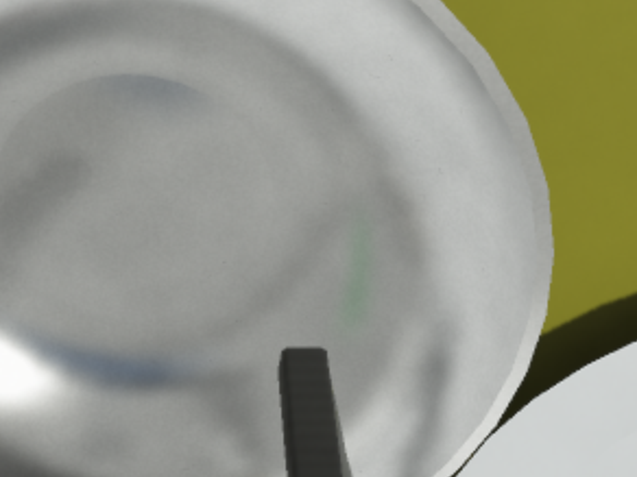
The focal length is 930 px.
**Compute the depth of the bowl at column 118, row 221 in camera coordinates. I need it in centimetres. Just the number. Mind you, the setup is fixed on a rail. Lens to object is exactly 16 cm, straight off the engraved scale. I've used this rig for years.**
16

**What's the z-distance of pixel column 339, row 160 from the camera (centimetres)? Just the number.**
15.6

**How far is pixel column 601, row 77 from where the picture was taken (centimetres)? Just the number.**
15.9

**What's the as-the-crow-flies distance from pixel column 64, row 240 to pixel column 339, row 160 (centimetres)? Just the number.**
5

